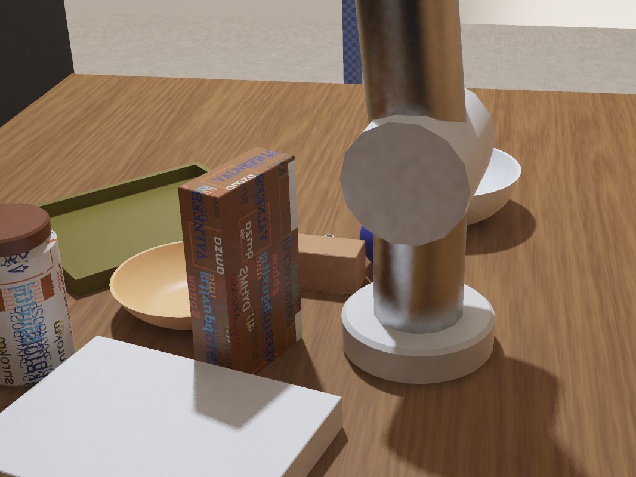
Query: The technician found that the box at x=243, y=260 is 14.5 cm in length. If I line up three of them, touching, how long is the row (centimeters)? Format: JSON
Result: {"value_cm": 43.5}
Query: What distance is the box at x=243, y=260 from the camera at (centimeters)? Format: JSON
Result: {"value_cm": 63.2}
